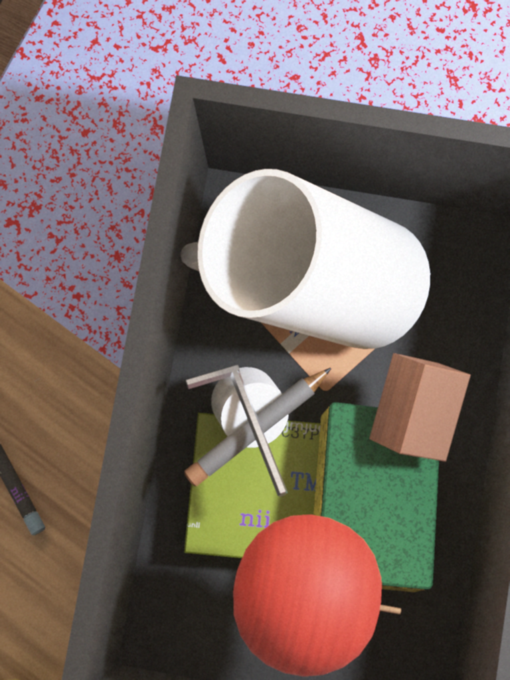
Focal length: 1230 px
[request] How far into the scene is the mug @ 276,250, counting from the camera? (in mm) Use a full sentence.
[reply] The distance between the lens and the mug @ 276,250 is 639 mm.
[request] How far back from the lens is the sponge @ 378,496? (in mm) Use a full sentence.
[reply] The camera sees the sponge @ 378,496 at a depth of 613 mm.
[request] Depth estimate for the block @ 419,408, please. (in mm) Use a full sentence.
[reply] The scene depth at the block @ 419,408 is 584 mm.
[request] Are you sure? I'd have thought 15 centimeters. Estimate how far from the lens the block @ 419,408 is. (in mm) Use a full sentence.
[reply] Measured from the camera, the block @ 419,408 is 584 mm away.
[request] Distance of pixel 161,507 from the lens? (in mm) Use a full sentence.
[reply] Along the camera's viewing axis, pixel 161,507 is 677 mm out.
